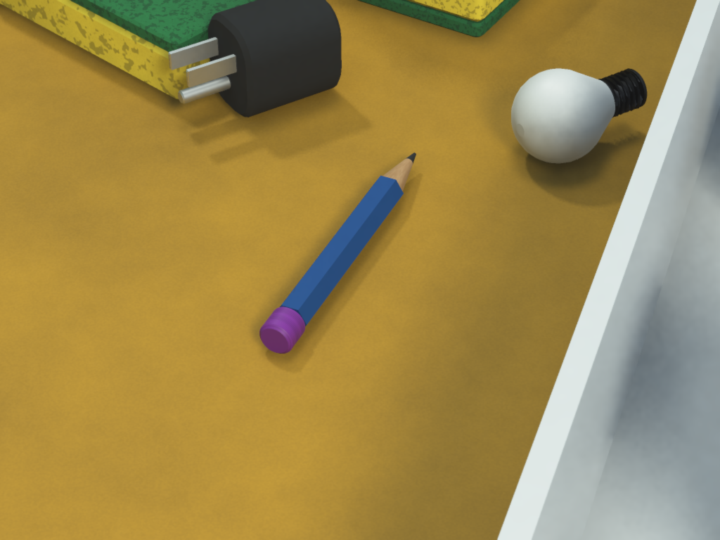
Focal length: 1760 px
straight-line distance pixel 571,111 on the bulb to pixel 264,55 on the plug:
10.4 centimeters
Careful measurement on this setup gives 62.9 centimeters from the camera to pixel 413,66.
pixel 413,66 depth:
62.9 centimeters
